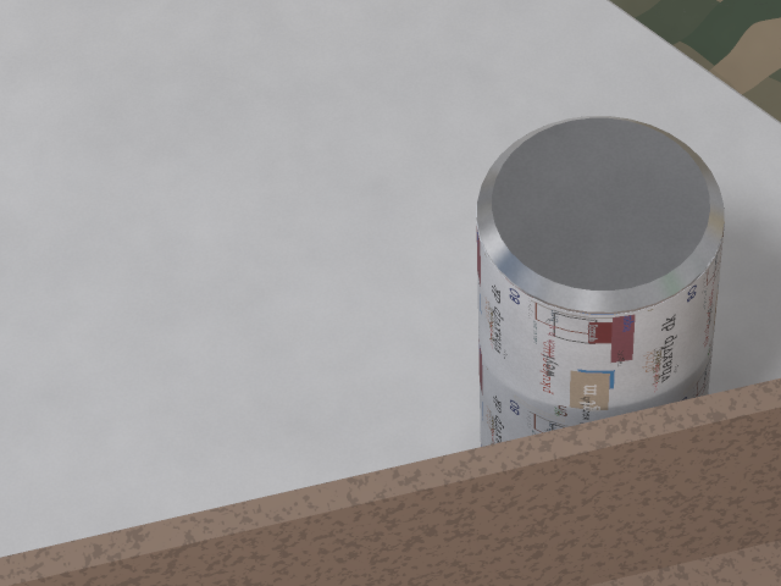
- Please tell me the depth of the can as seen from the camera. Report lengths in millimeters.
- Approx. 751 mm.
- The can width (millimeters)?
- Approx. 65 mm.
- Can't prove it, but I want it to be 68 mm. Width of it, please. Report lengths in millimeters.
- Approx. 65 mm.
